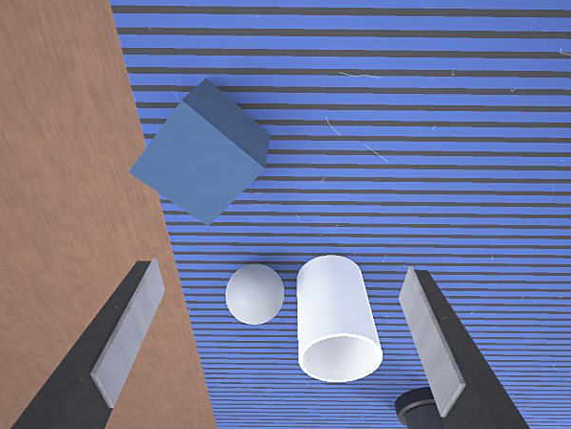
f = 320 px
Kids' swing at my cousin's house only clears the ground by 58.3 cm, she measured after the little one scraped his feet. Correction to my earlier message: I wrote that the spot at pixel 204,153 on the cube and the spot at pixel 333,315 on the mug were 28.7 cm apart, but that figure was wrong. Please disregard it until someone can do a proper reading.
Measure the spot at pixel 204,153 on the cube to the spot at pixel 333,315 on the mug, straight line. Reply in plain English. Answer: From the spot at pixel 204,153 on the cube to the spot at pixel 333,315 on the mug it is 16.2 cm.
